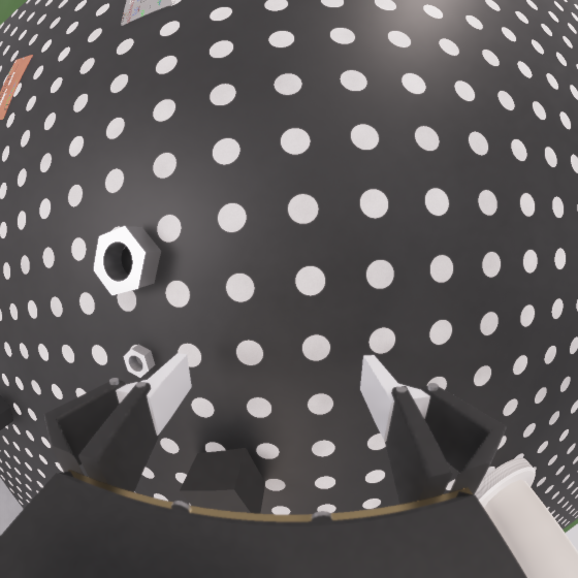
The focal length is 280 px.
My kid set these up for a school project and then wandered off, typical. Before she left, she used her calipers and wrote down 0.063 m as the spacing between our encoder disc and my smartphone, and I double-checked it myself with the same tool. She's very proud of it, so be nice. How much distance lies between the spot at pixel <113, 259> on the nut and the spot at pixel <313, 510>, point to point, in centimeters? 26.8 cm
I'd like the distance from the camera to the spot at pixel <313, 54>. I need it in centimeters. Depth: 13.6 cm.
